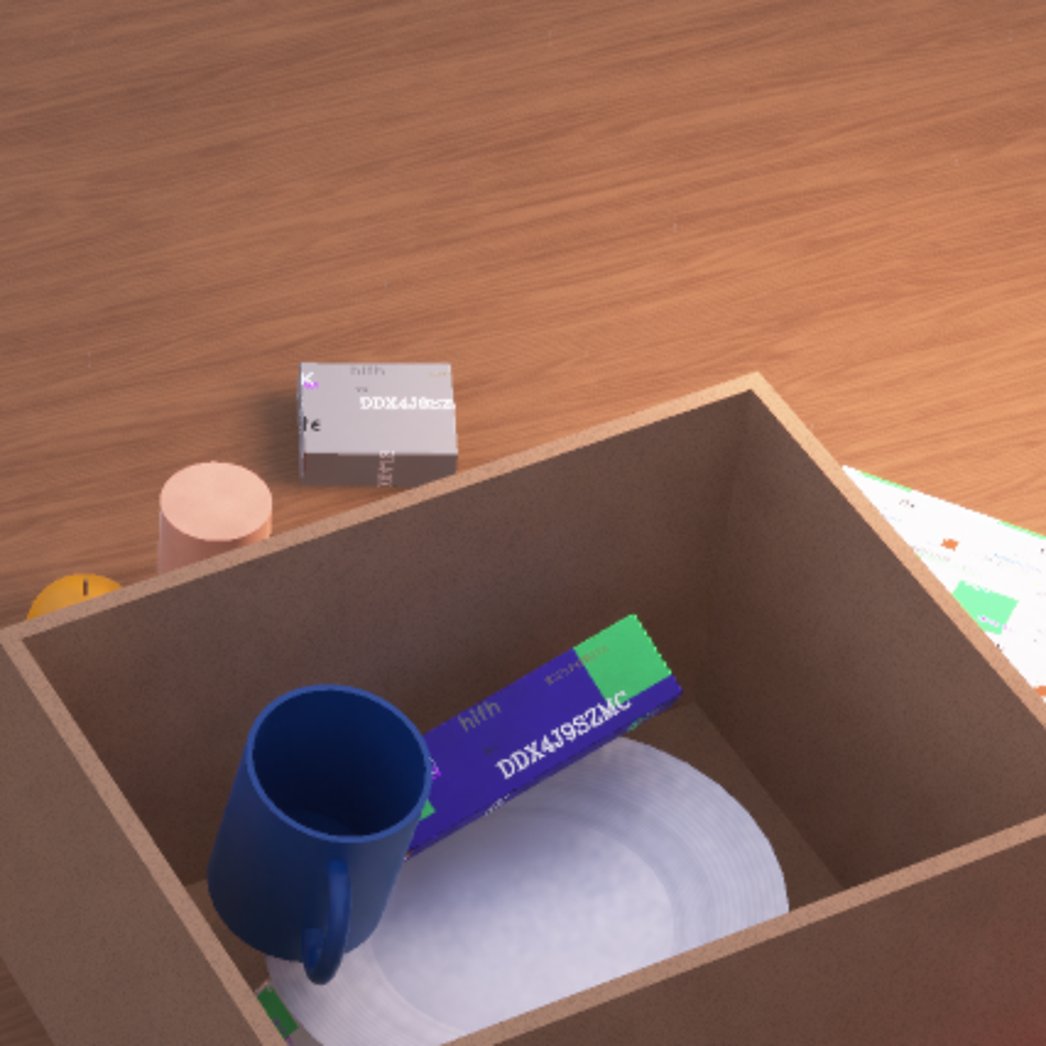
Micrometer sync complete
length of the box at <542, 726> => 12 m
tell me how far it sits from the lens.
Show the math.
12 m can't be right, so I'll go by the picture.
True size ≈ 12.3 cm
Edge pixels: (433, 787), (659, 655)
Apparent size = √((659 − 433)² + (787 − 655)²) = 262 px
Focal length ≈ 4240 px
Distance = focal length × true size / apparent size = 4240 × 12.3 / 262 = 199.1 cm
